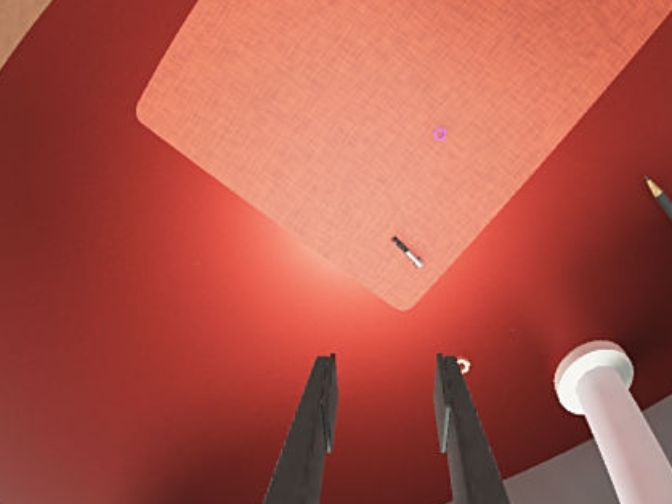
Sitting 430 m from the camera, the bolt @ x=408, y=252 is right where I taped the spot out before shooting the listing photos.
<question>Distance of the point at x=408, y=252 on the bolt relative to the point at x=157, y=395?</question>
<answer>Around 369 mm, point to point.</answer>
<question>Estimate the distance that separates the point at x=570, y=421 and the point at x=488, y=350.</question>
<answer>Approximately 155 mm.</answer>
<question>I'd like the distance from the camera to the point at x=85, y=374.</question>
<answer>Around 568 mm.</answer>
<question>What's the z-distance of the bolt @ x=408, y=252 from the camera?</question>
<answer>It looks closer to 431 mm, so I'd double-check that 430 m.</answer>
